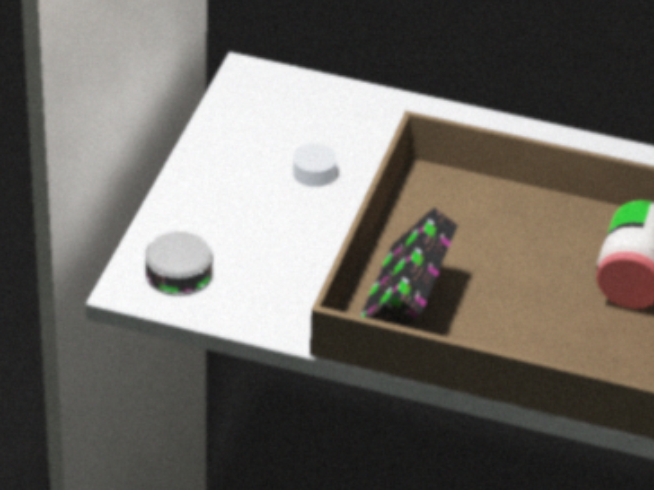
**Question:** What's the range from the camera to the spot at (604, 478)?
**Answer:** 4.2 metres.

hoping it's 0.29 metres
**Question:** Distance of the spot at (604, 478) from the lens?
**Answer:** 4.2 metres.

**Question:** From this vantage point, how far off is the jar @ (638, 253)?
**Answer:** 3.1 metres.

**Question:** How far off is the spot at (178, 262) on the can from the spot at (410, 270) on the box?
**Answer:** 0.3 metres.

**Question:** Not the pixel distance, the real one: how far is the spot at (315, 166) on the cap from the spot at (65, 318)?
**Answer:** 0.38 metres.

